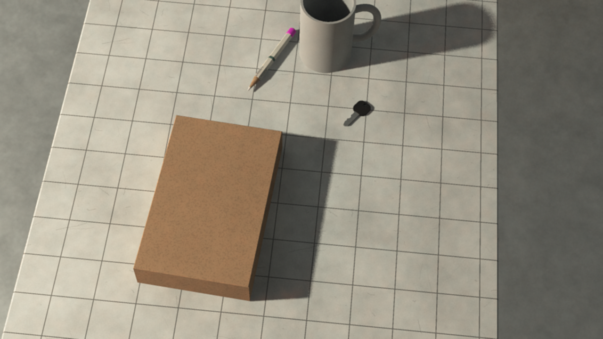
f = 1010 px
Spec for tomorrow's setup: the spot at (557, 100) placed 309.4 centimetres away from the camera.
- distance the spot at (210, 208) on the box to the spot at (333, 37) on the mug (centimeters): 27.4
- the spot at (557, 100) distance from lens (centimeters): 223.1
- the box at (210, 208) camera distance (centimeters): 118.7
